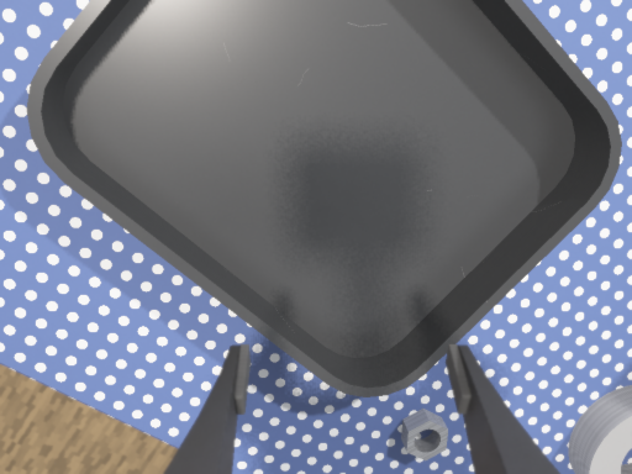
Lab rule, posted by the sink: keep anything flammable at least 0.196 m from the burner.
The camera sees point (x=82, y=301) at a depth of 0.243 m.
